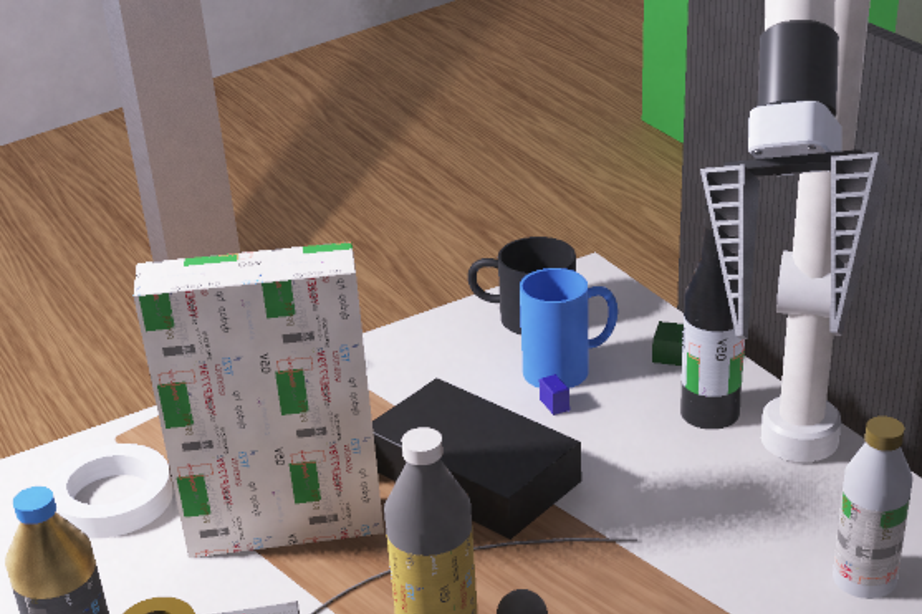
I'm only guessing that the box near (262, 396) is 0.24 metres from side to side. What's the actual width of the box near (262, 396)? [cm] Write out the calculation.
Distance from the camera ≈ 123.7 cm
Edges: (158, 411), (367, 388)
Span in pixels = √((367 - 158)² + (411 - 388)²) = 210 px
Focal length ≈ 1470 px
Real span = distance from the camera × span in pixels / focal length = 123.7 × 210 / 1470 = 17.7 cm
